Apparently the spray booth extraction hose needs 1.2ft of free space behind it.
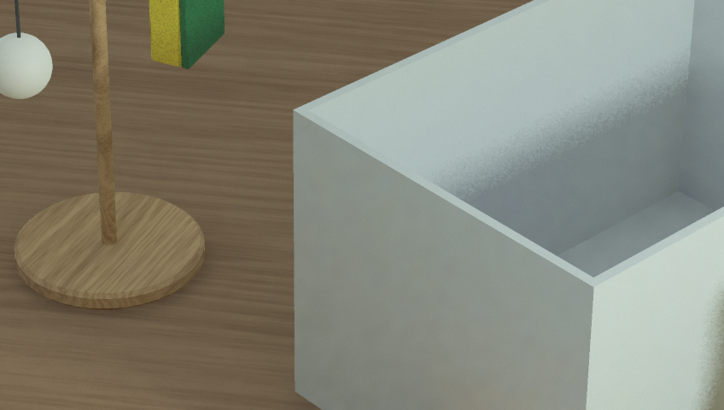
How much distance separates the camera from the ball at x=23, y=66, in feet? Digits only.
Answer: 5.8
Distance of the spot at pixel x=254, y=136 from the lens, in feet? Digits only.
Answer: 7
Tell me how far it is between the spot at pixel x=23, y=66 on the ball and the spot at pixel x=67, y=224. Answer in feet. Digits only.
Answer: 0.8
